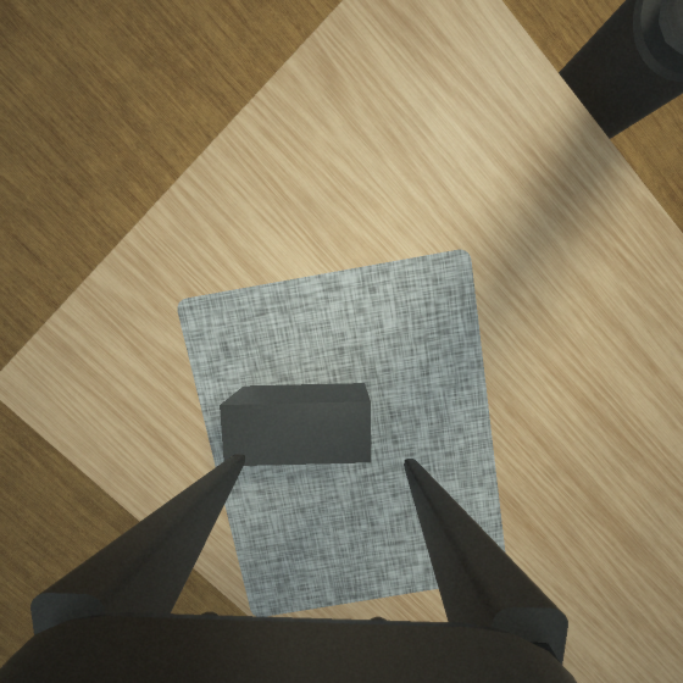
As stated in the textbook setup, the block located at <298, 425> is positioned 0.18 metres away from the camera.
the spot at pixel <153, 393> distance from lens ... 0.223 metres
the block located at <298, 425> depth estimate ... 0.18 metres
